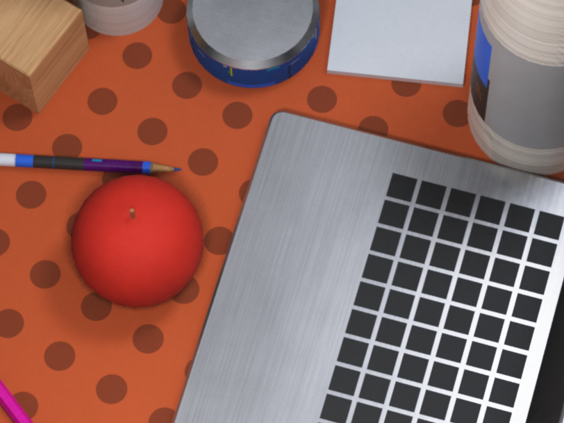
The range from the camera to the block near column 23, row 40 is 1.57m.
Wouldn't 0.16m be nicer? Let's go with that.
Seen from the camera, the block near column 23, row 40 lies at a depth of 1.57m.
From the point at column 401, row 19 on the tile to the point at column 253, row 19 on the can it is 0.1m.
